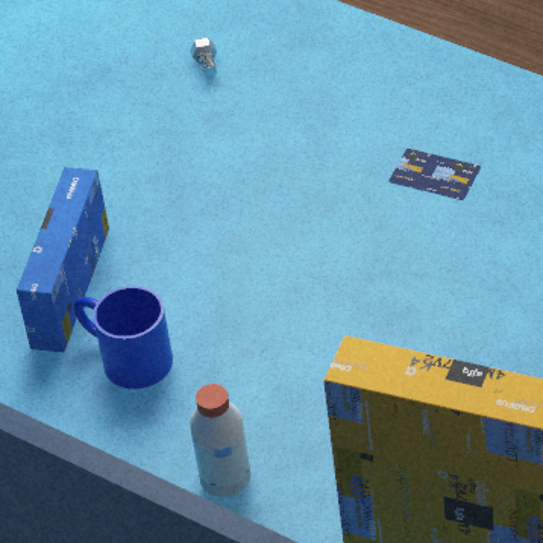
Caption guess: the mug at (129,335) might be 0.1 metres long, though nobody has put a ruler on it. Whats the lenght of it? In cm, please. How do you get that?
Distance from the camera ≈ 257.1 cm
Edge pixels: (114, 290), (139, 387)
Span in pixels = √((139 − 114)² + (387 − 290)²) = 100 px
Focal length ≈ 2600 px
Actual span = distance from the camera × span in pixels / focal length = 257.1 × 100 / 2600 = 9.9 cm
